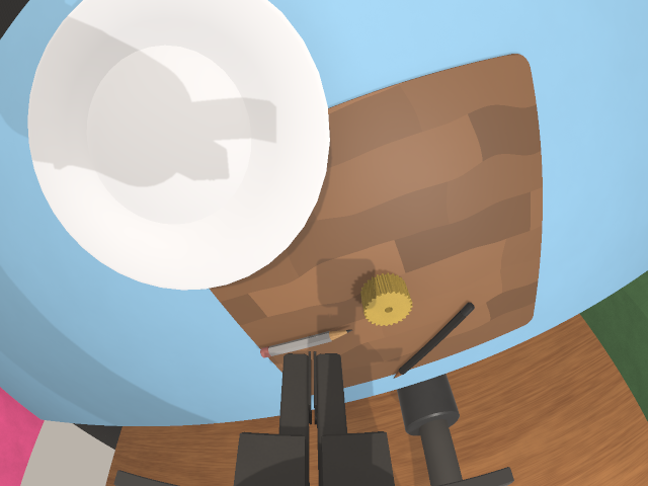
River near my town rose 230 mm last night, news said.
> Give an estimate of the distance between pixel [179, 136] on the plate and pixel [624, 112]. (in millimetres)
Around 376 mm.
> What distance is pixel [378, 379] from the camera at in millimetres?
It's 348 mm away.
